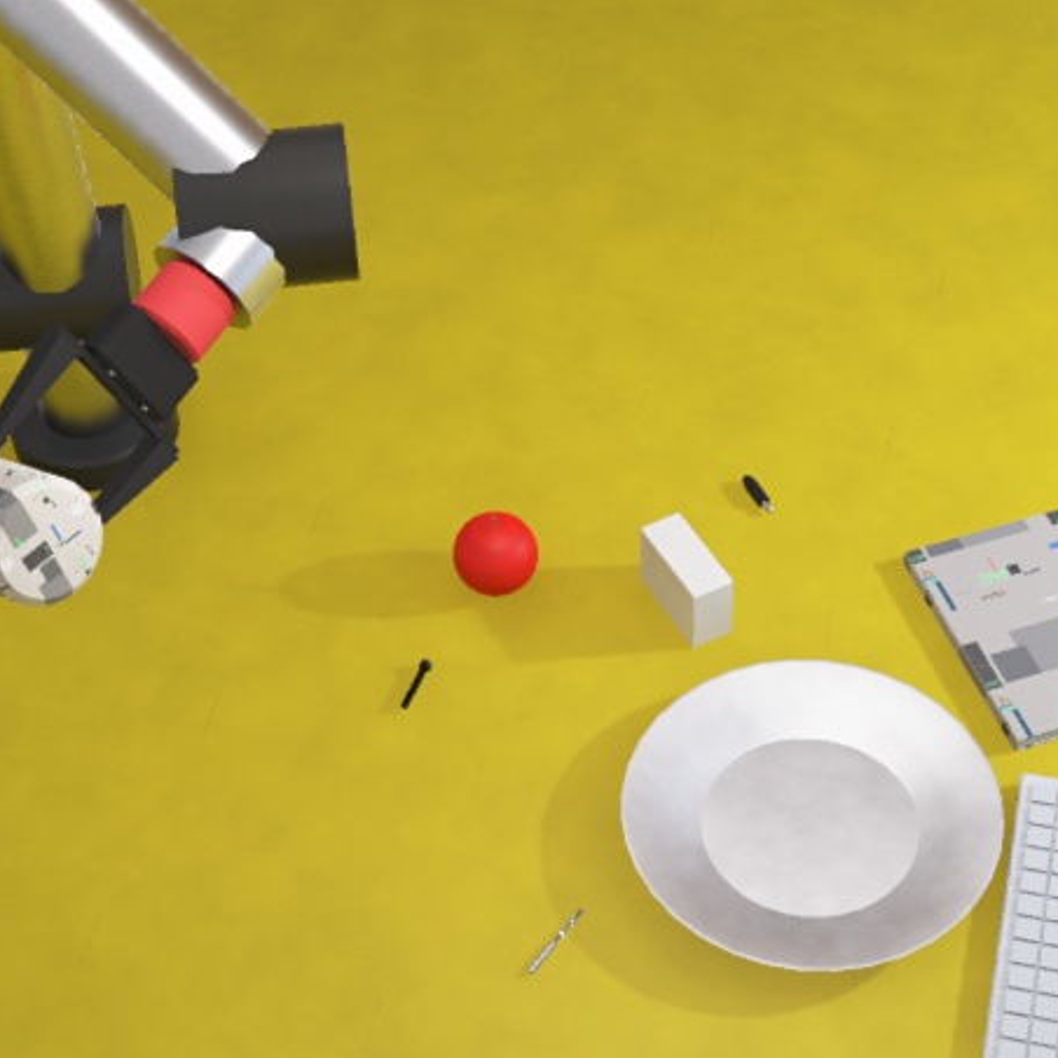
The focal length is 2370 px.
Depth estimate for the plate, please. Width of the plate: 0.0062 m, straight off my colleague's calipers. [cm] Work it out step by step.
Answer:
0.0062 m can't be right, so I'll go by the picture.
True size ~ 26.2 cm
Edge pixels: (621, 815), (1002, 815)
Apparent size = 1002 - 621 = 381 px
Depth = focal length * true size / apparent size = 2370 * 26.2 / 381 = 163.0 cm
